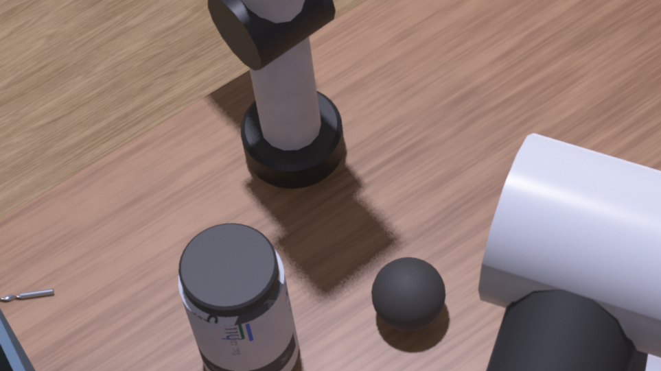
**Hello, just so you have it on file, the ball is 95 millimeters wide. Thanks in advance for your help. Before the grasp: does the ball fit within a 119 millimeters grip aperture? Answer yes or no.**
Yes.

